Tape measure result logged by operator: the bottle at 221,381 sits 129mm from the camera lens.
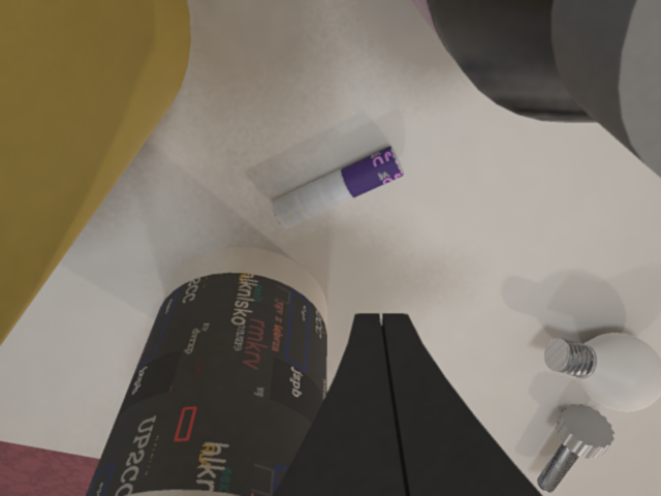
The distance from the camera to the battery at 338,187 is 150mm.
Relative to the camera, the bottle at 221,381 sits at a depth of 129mm.
